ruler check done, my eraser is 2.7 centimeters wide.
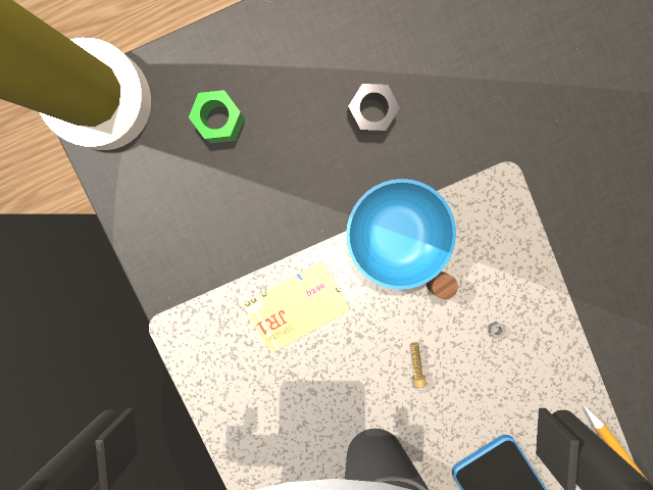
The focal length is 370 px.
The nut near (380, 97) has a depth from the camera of 32.9 centimeters.
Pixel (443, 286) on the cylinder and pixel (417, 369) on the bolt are 8.3 centimeters apart.
